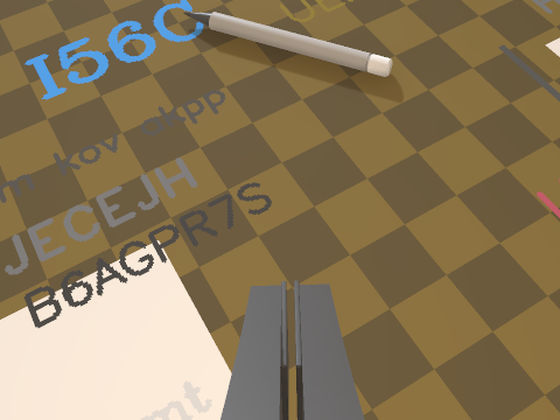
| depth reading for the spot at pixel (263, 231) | 21.9 cm. |
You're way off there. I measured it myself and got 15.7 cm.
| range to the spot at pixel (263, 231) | 15.7 cm. |
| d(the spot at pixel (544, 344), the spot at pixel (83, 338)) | 10.9 cm. |
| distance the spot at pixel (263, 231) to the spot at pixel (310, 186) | 1.9 cm. |
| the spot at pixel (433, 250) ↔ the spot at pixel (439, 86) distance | 5.7 cm. |
